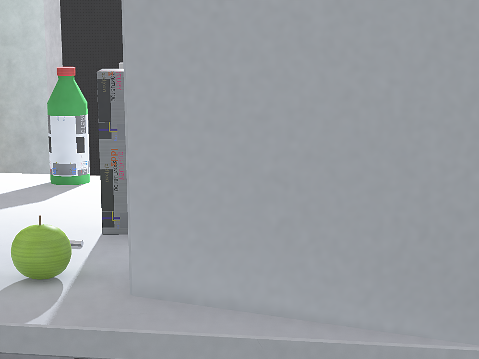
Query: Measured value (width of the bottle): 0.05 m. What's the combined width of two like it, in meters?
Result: 0.1 m
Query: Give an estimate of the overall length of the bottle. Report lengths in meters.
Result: 0.15 m
